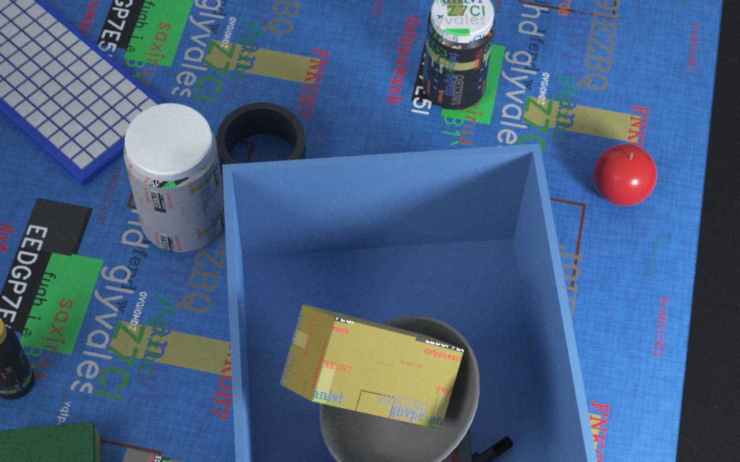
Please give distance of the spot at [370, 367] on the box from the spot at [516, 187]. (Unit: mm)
292

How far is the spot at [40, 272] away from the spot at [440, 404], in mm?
472

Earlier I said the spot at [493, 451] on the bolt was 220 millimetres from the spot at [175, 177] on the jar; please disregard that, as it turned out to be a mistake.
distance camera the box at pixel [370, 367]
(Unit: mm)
1169

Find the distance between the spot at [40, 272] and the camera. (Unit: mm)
1432

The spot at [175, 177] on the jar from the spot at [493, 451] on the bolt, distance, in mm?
399

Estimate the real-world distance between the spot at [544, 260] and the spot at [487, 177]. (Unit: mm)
109

